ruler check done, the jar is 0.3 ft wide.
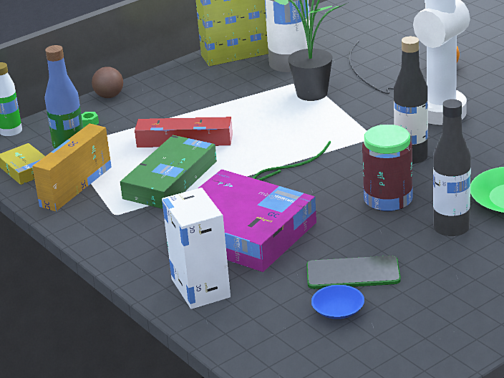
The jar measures 0.3 ft across.
